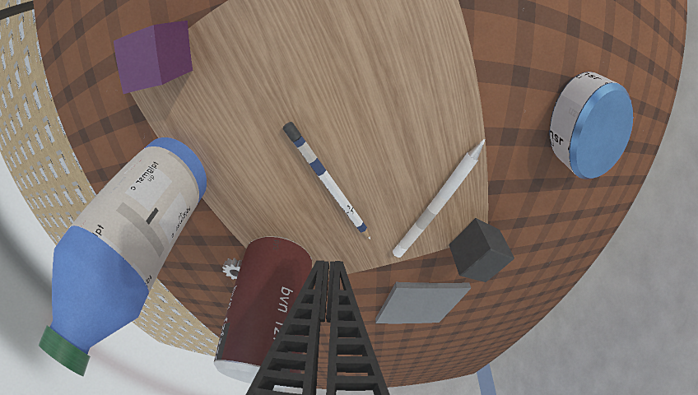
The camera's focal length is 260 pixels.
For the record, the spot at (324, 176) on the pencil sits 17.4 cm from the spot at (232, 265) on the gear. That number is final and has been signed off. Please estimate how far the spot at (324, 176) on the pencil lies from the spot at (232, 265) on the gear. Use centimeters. 17.4 cm
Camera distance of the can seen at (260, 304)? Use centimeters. 18.8 cm
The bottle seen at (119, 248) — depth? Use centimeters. 10.5 cm
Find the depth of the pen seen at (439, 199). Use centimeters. 21.3 cm
